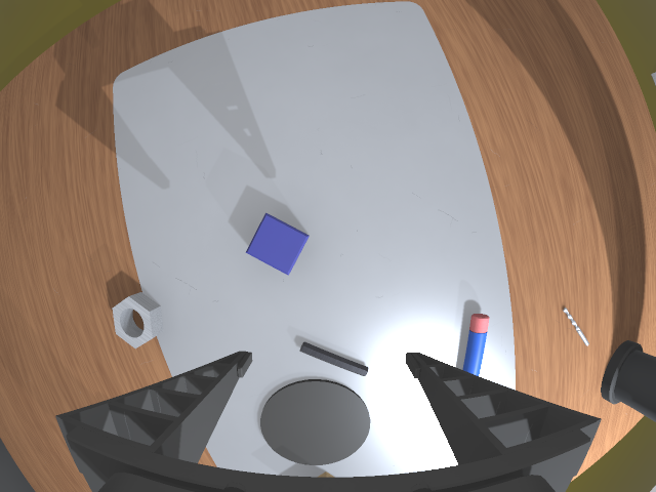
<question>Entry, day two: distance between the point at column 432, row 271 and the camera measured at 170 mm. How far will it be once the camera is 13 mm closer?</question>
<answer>157 mm</answer>
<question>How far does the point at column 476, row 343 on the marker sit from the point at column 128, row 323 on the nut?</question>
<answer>214 mm</answer>
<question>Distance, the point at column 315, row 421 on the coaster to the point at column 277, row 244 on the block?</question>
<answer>114 mm</answer>
